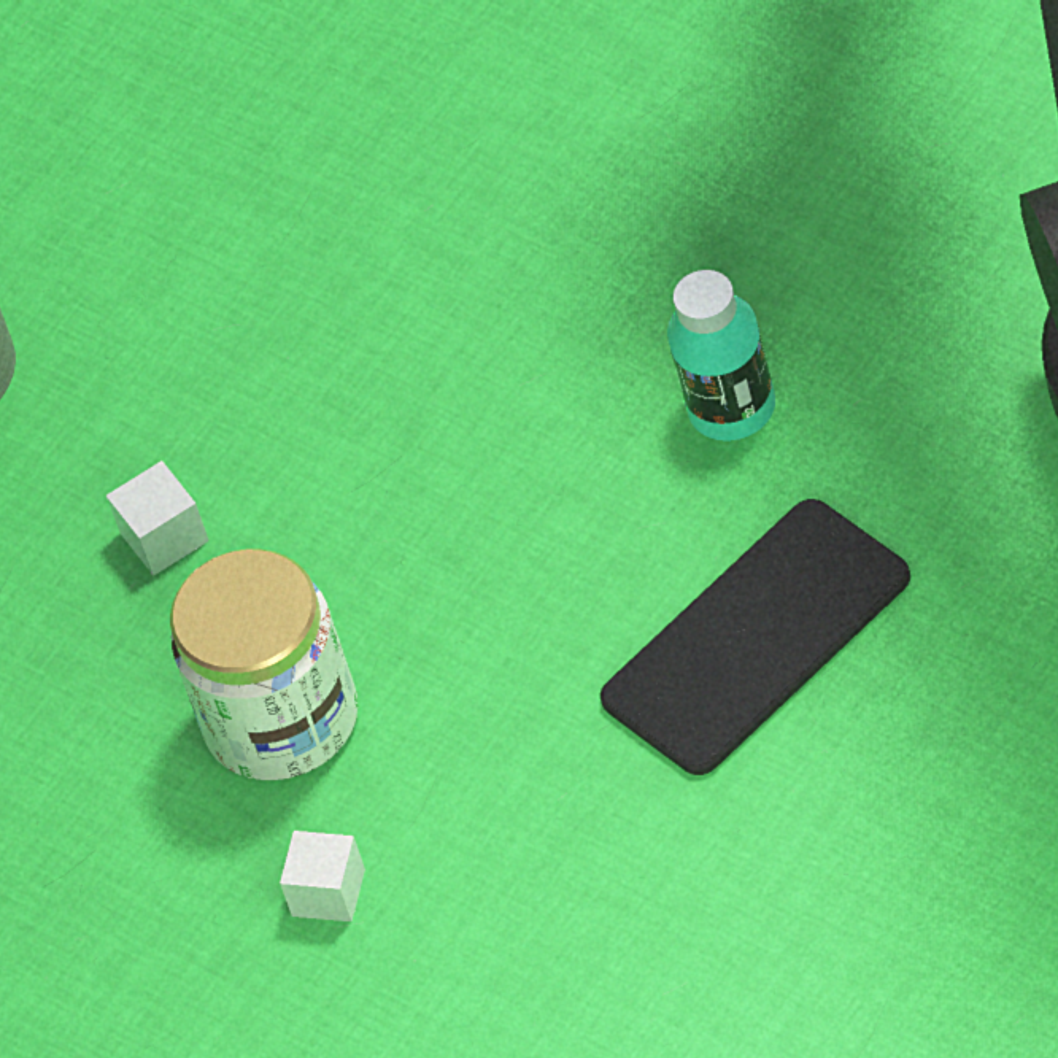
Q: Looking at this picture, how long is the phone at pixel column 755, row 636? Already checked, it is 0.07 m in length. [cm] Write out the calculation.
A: Real size ≈ 7.0 cm (given)
There's nothing to calculate: the length is 7.0 cm.
